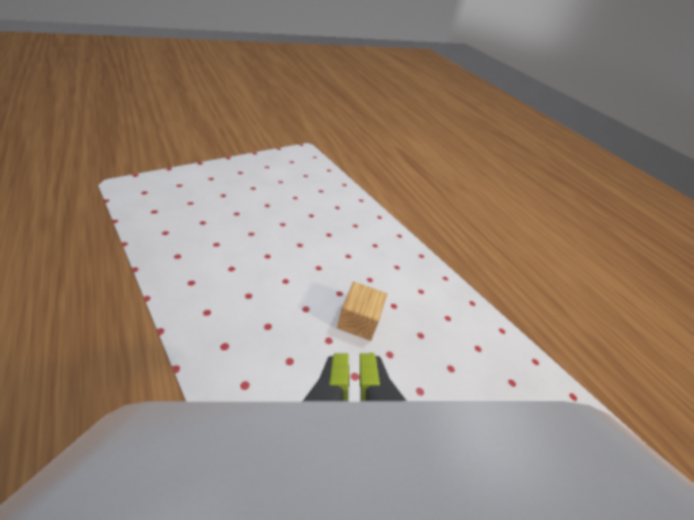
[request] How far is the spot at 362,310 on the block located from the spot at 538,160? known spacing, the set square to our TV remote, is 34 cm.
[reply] About 46.3 cm.
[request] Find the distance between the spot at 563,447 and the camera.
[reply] About 6.1 cm.
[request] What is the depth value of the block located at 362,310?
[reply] About 25.1 cm.
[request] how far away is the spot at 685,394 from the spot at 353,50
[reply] About 84.6 cm.
